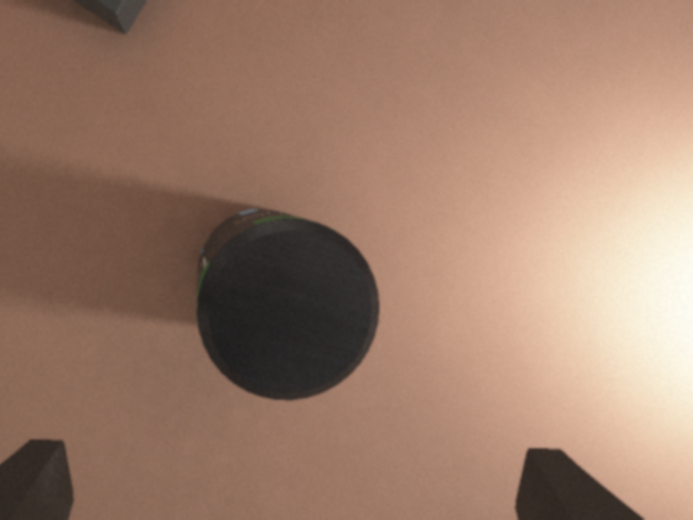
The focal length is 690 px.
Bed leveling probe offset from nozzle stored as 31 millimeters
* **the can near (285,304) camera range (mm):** 243
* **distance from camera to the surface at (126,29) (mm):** 329
